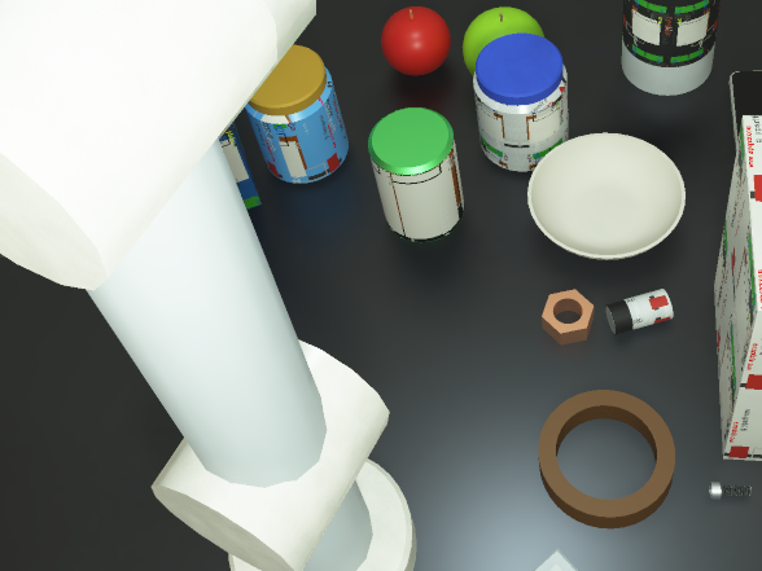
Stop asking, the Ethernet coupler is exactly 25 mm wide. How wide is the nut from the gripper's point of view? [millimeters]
43 mm
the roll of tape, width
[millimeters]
Maybe 101 mm.
